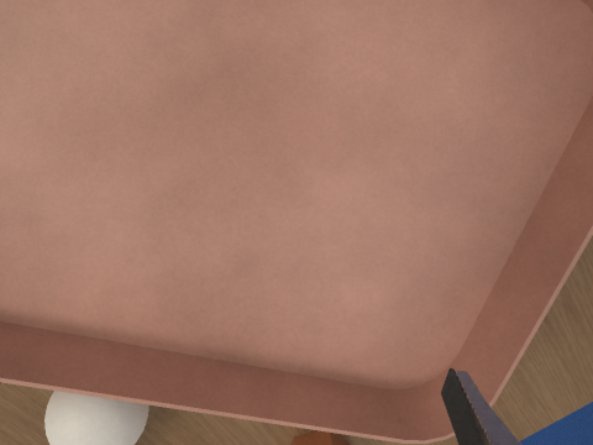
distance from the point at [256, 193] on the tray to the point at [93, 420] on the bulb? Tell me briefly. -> Straight line: 12.8 cm.
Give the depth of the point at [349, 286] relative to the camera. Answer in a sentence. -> That's 23.6 cm.
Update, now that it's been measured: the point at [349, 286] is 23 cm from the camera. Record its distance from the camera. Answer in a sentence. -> The stated value is 23 cm.
